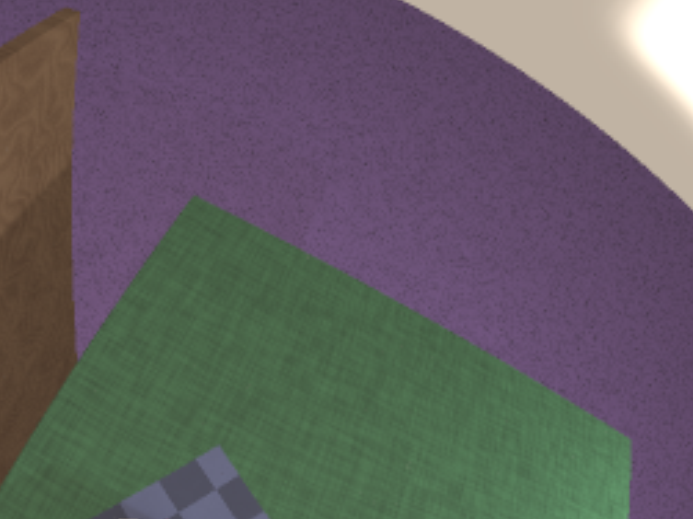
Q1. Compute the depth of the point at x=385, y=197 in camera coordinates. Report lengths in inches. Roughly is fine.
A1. 88 inches.

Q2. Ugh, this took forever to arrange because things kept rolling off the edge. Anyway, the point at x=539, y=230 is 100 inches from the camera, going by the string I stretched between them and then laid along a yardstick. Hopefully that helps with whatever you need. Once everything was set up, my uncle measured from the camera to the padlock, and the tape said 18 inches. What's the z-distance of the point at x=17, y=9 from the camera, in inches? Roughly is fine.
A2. 78 inches.

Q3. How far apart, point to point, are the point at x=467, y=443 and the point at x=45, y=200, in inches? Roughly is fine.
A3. 23 inches.

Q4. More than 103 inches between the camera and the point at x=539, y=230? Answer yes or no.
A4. No.

